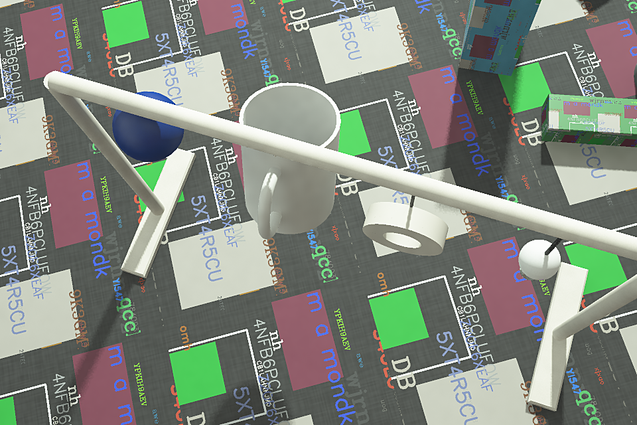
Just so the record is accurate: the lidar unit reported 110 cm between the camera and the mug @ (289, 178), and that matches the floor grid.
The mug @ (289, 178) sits 110 cm from the camera.
